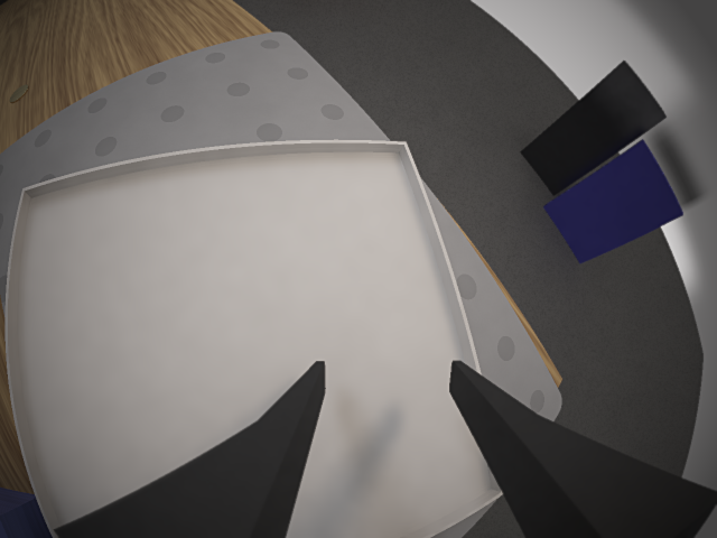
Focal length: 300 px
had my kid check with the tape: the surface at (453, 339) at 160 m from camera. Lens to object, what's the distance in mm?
Roughly 160 mm. The 160 m figure must have the wrong number or unit.
